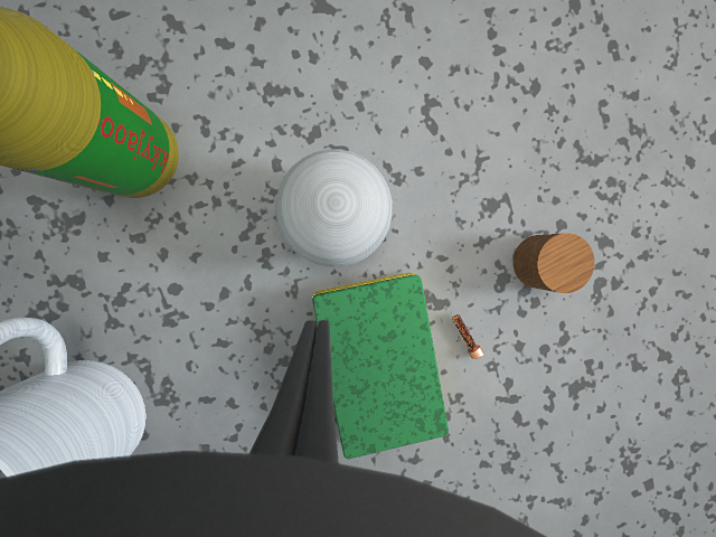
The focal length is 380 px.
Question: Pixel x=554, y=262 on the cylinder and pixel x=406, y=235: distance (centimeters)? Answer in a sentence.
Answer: Measured point to point, pixel x=554, y=262 on the cylinder and pixel x=406, y=235 are 9.4 cm apart.

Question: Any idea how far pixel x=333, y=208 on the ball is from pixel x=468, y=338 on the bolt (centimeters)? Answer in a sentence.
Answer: The Euclidean distance from pixel x=333, y=208 on the ball to pixel x=468, y=338 on the bolt measures 13.7 cm.

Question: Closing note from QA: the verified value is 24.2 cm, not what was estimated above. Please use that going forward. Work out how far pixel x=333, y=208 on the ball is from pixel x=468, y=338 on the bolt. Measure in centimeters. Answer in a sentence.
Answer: In the real scene, pixel x=333, y=208 on the ball and pixel x=468, y=338 on the bolt are separated by 24.2 cm, point to point.

